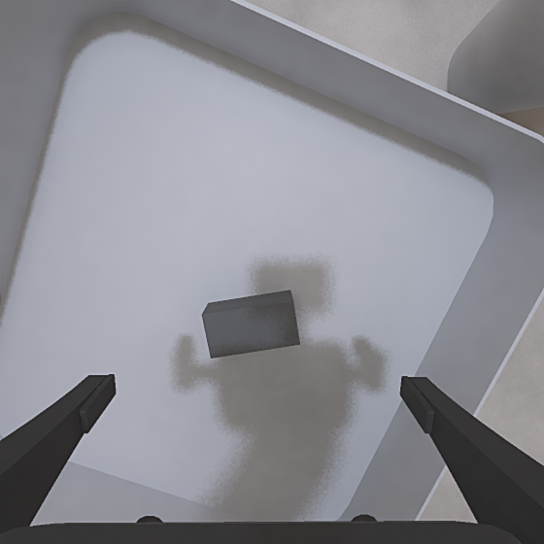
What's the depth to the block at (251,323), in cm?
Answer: 22.6 cm
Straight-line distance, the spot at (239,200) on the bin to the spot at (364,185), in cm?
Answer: 8.2 cm
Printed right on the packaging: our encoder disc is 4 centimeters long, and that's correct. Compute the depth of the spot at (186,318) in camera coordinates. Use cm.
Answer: 25.3 cm
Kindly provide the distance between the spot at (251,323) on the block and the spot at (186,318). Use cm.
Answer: 5.4 cm
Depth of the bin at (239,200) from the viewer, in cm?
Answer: 23.8 cm
